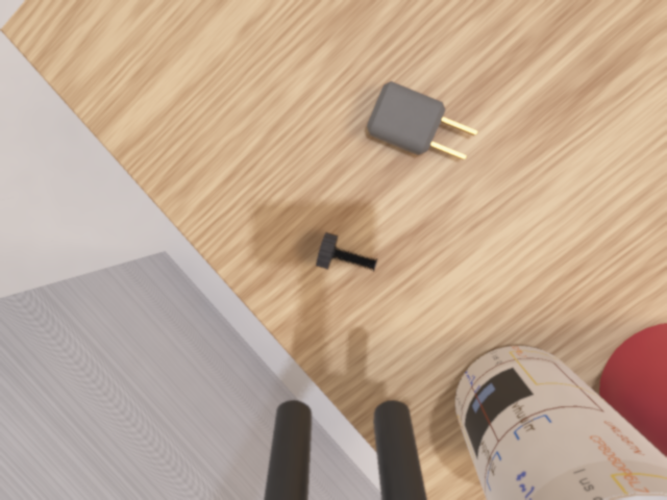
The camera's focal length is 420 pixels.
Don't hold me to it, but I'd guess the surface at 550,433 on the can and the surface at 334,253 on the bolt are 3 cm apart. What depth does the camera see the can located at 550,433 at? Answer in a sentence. Seen from the camera, the can located at 550,433 lies at a depth of 15.2 cm.
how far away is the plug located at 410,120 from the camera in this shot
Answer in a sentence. The plug located at 410,120 has a depth from the camera of 20.5 cm.
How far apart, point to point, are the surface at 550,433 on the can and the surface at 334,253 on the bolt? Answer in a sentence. The 3D distance between the surface at 550,433 on the can and the surface at 334,253 on the bolt comes to 12.3 cm.
